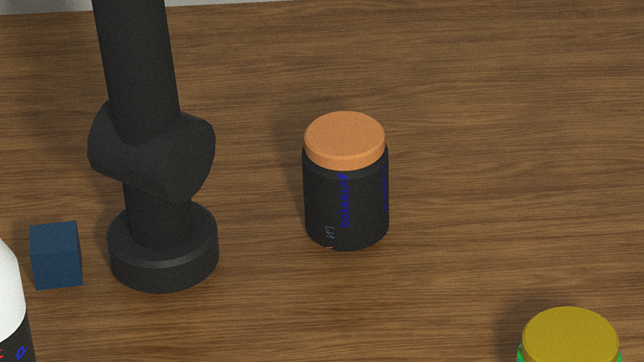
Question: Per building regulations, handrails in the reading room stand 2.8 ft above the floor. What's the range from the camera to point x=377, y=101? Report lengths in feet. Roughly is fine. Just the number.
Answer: 5

